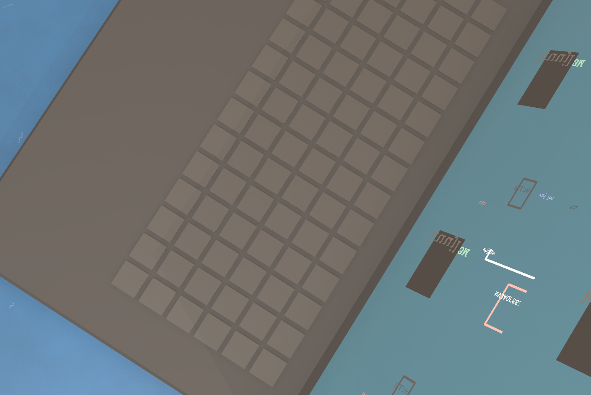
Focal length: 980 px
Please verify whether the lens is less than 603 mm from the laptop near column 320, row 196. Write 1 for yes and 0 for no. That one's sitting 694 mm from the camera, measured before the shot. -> 0.
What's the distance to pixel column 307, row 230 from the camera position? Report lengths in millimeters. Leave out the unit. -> 690
